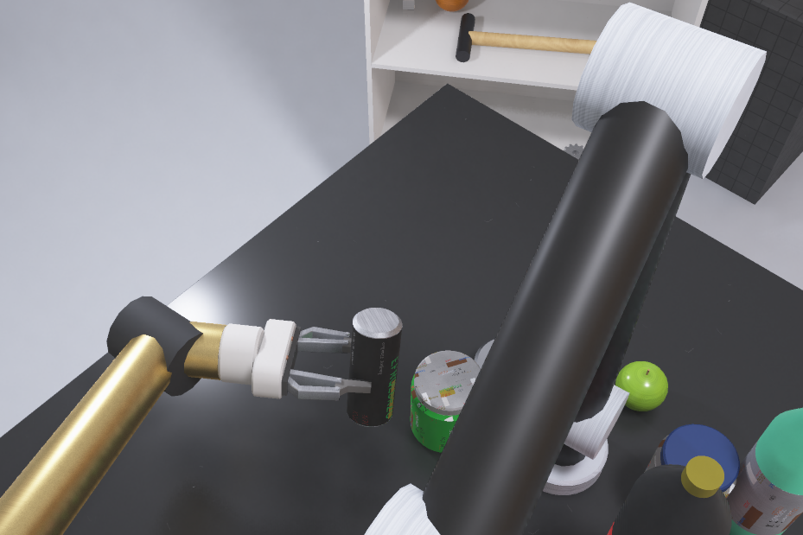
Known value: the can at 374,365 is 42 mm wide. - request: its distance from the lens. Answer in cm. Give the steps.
True size = 4.2 cm (given)
Edges: (349, 364), (397, 369)
Size in the image = sqrt((397 - 349)**2 + (369 - 364)**2) = 48 px
Focal length ~ 900 px
Distance from the camera = focal length * true size / size in the image = 900 * 4.2 / 48 = 78.8 cm
